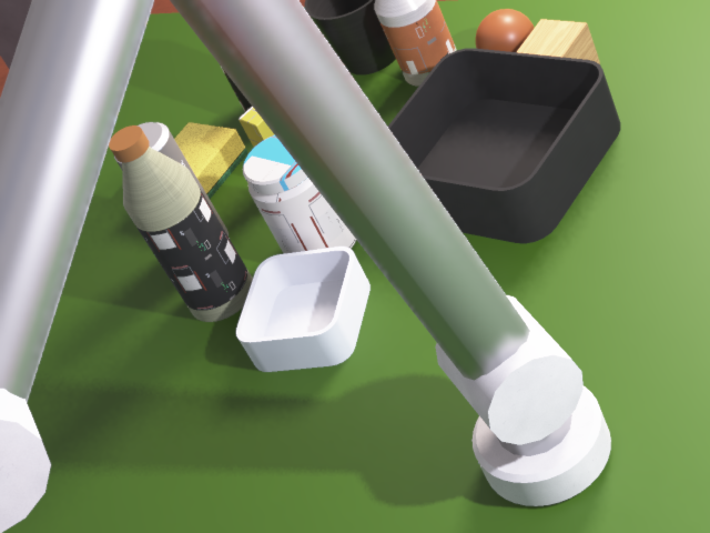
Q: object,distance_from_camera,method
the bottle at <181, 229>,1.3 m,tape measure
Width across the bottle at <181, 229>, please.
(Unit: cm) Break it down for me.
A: Distance from the camera ≈ 130.0 cm (your figure)
Opposite edges: (145, 240), (208, 203)
Size in the image = √((208 − 145)² + (240 − 203)²) = 73 px
Focal length ≈ 1510 px
True size = distance from the camera × size in the image ÷ focal length = 130.0 × 73 ÷ 1510 = 6.3 cm
